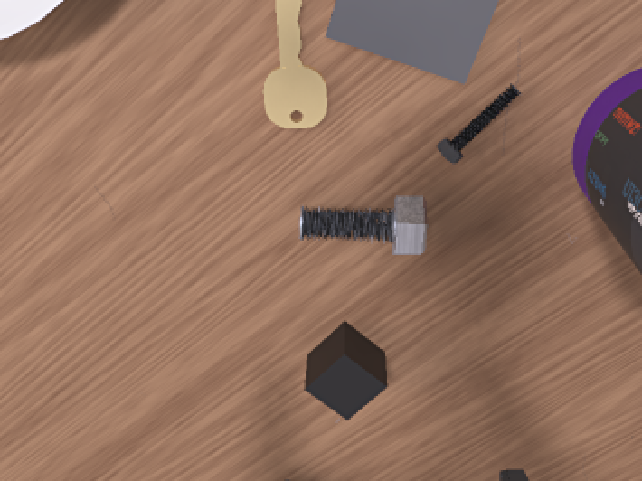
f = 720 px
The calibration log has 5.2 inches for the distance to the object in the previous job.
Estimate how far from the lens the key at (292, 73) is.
8.7 inches.
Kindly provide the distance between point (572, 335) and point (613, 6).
4.7 inches.
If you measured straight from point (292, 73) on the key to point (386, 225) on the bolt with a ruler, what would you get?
2.2 inches.
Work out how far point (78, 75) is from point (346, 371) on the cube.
5.1 inches.
